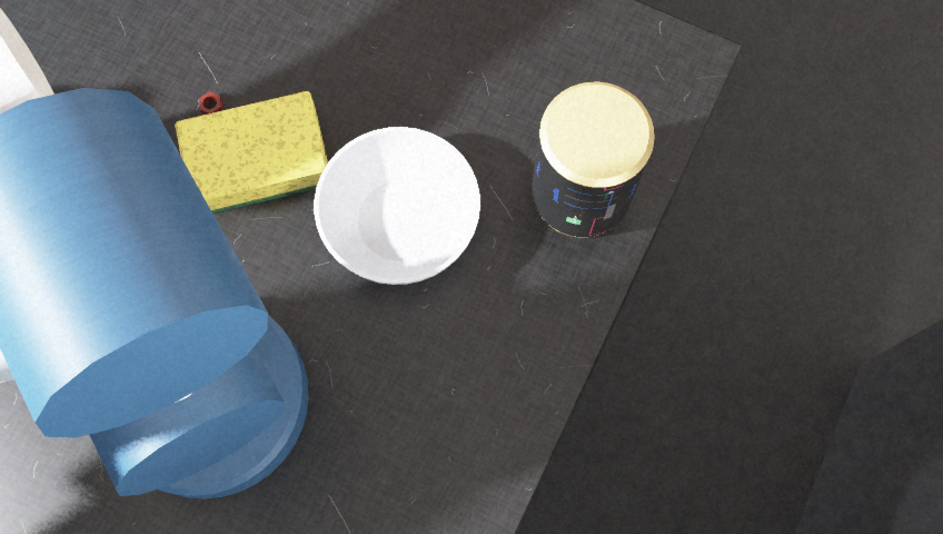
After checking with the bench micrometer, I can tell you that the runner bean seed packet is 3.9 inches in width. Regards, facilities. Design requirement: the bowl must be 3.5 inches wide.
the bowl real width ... 4.5 inches
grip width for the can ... 2.7 inches
